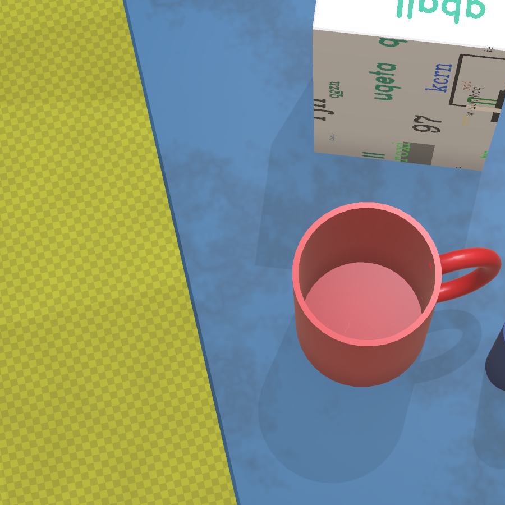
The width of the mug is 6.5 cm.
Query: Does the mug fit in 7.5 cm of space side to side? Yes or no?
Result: Yes
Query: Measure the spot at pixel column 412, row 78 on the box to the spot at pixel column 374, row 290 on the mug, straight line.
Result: 11.8 cm
